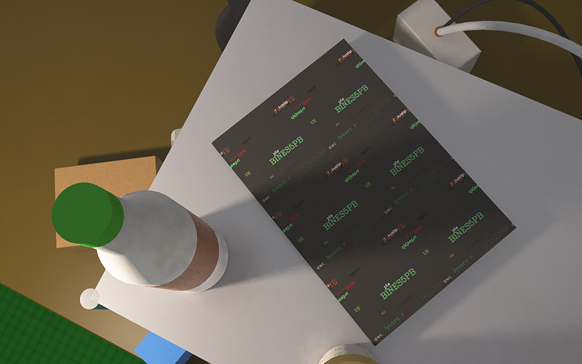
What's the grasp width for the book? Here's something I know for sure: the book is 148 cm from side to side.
Roughly 148 mm. The 148 cm figure must have the wrong number or unit.
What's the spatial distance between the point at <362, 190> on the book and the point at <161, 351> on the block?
About 462 mm.
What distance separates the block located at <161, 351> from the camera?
I'd say 838 mm.
